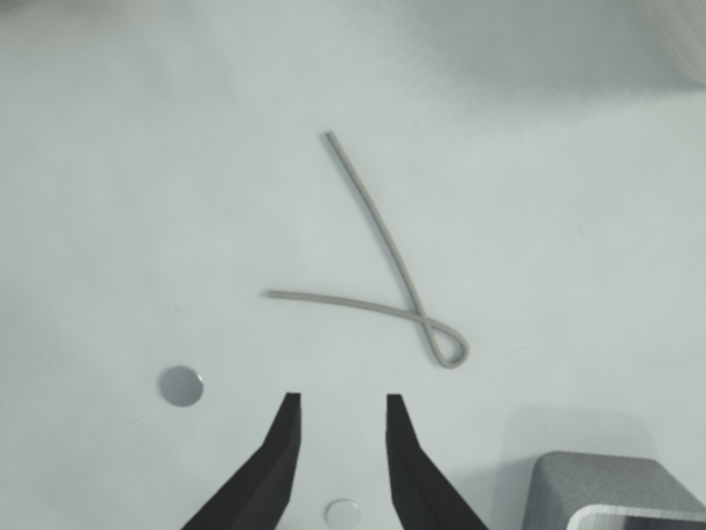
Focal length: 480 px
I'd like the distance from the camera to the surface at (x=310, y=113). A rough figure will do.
about 24 centimetres

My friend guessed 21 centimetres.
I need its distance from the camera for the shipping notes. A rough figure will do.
about 24 centimetres

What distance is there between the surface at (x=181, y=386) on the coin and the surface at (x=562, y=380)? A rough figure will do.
about 21 centimetres

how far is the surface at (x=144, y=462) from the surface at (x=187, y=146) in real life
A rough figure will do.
about 18 centimetres

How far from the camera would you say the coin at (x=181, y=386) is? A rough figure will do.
about 26 centimetres

